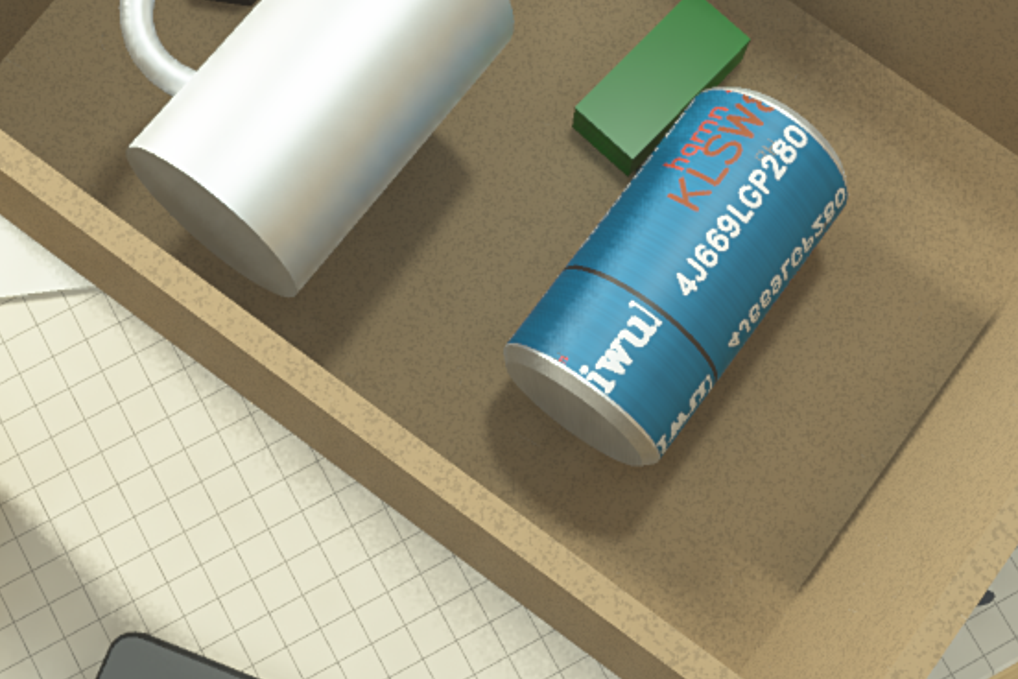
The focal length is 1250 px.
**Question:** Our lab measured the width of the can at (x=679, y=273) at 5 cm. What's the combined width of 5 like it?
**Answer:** 25 cm

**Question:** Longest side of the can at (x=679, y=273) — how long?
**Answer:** 10 cm

